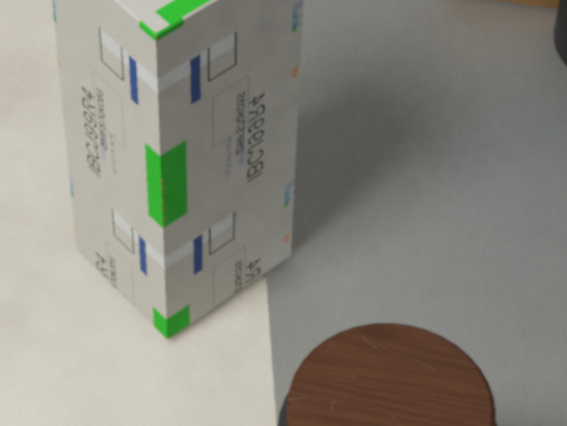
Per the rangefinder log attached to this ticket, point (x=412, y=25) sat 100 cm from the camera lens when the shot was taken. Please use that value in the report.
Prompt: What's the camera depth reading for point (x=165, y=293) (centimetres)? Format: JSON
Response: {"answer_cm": 83.7}

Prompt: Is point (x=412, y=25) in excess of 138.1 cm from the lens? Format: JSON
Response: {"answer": false}

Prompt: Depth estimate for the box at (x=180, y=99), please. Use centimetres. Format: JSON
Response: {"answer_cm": 74.6}

